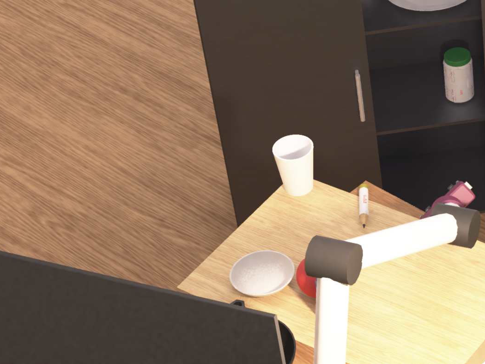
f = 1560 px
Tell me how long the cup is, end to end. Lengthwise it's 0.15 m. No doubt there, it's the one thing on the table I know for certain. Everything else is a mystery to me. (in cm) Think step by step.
True size = 15.0 cm (given)
So the length is 15.0 cm.
